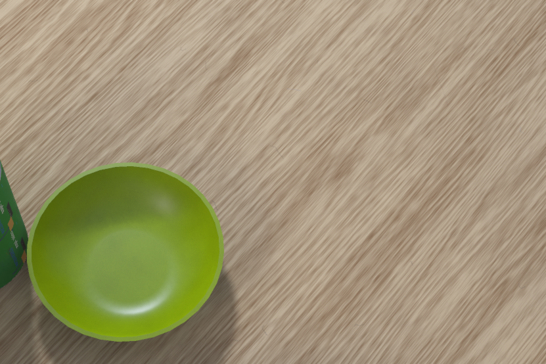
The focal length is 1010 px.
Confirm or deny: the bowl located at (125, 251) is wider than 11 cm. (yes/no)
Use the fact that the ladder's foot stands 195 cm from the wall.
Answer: yes
